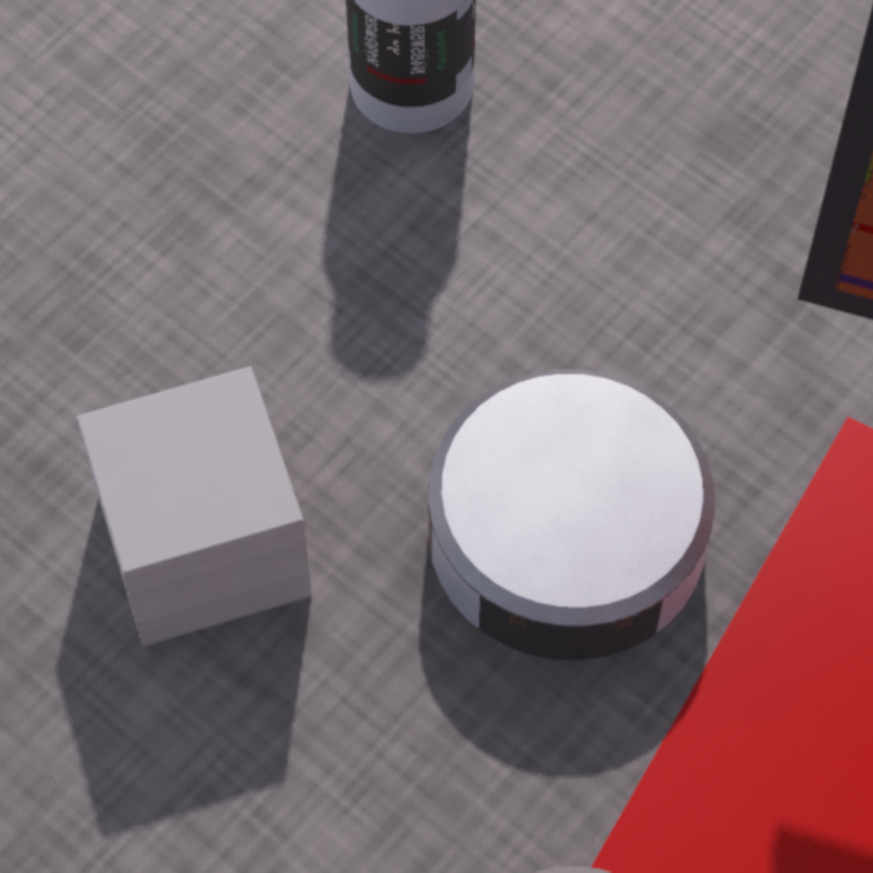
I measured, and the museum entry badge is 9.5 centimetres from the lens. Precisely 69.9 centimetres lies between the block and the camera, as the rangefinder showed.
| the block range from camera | 69.9 centimetres. |
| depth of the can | 71.5 centimetres. |
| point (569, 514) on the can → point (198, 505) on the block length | 11 centimetres. |
